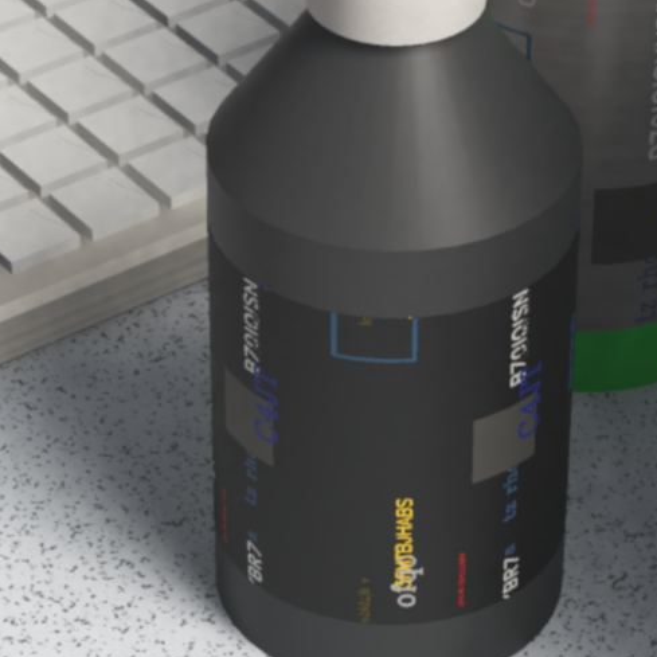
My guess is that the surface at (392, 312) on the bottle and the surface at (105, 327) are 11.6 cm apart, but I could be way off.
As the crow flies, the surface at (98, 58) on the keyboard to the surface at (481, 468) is 19.9 cm.
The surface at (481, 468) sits 66.9 cm from the camera.
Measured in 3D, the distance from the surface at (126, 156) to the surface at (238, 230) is 15.3 cm.
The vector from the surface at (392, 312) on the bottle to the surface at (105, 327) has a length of 14.7 cm.
